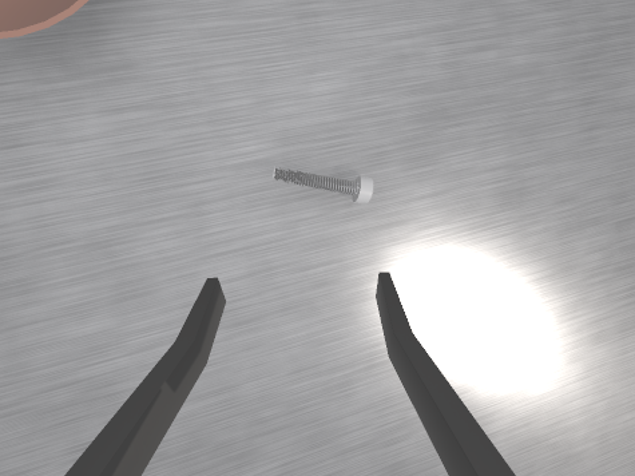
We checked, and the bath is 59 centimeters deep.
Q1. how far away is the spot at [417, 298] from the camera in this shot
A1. 23.1 centimeters

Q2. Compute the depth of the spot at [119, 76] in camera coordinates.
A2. 17.6 centimeters

